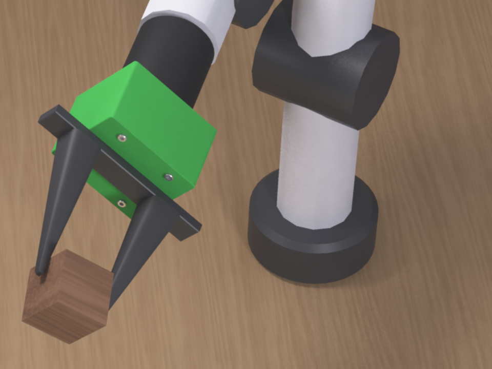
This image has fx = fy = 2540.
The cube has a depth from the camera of 1.27 m.
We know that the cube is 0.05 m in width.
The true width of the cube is 0.05 m.
